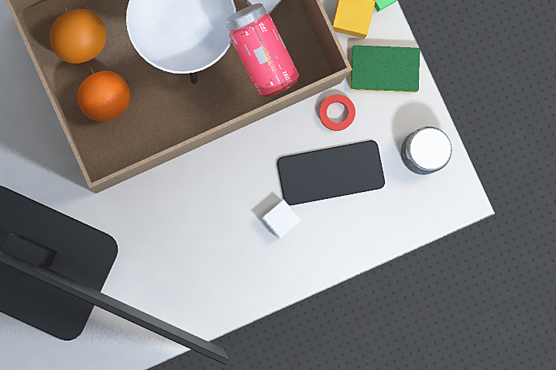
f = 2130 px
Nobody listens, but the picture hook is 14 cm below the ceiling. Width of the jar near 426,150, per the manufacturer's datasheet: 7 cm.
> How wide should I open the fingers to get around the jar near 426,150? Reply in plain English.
The true width of the jar near 426,150 is 7 cm.
